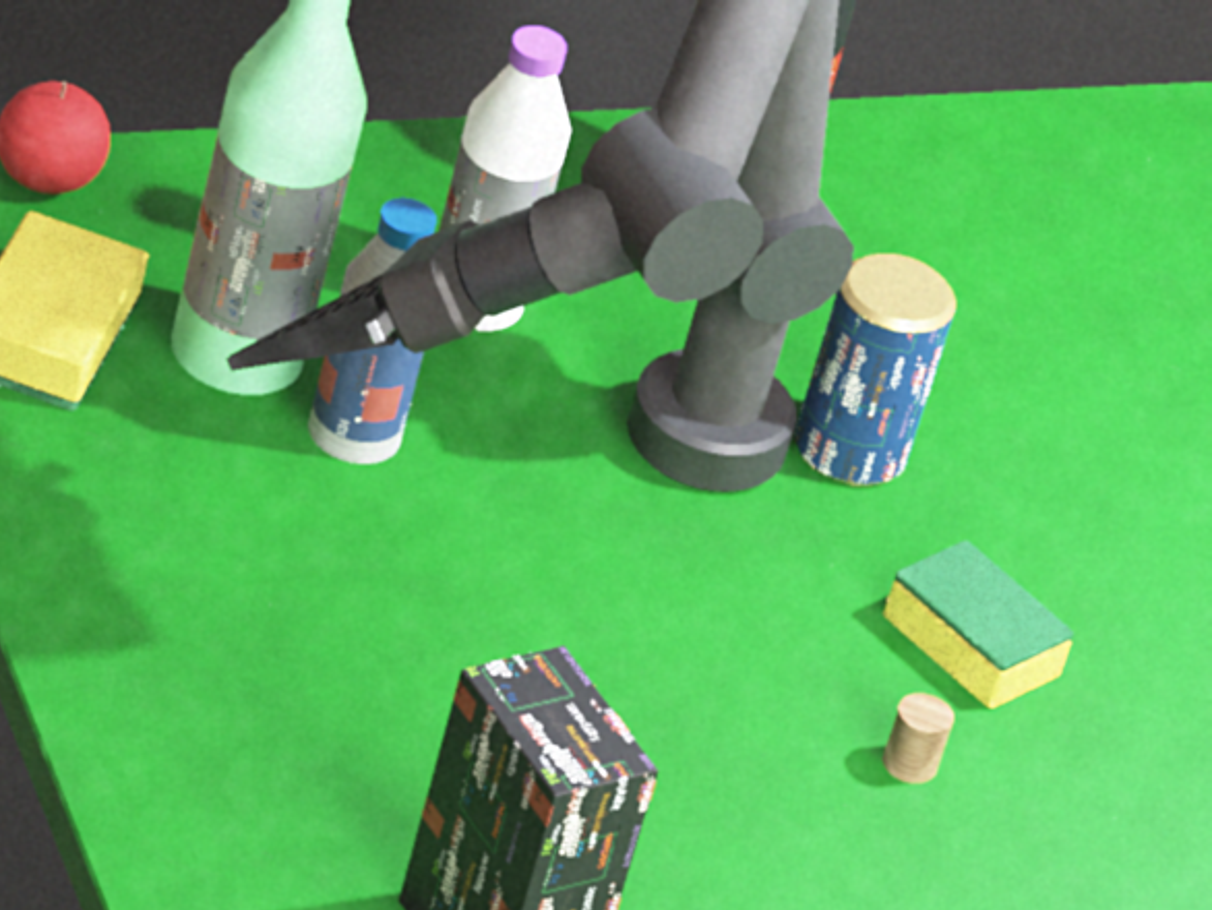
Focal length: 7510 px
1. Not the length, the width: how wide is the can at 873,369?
About 0.06 m
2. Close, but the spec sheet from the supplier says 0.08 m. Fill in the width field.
0.08 m
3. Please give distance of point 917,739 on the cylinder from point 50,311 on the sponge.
About 0.67 m
